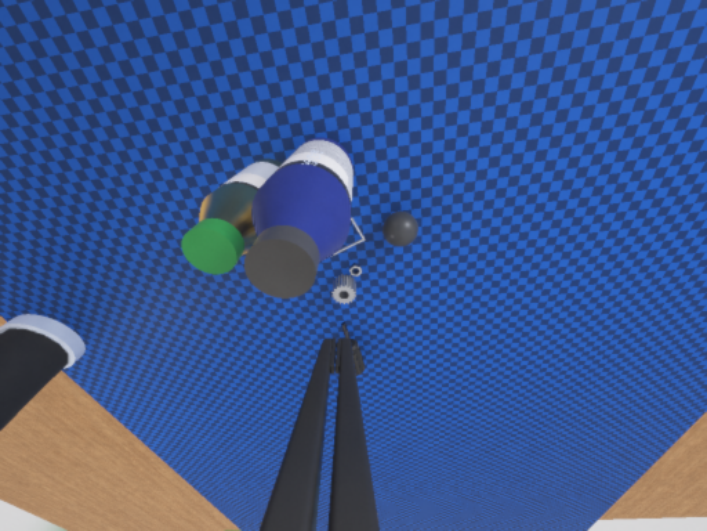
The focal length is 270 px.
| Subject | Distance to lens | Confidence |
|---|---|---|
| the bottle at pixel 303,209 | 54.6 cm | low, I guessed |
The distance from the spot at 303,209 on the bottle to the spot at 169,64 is 19.5 cm.
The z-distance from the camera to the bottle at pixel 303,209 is 13 cm.
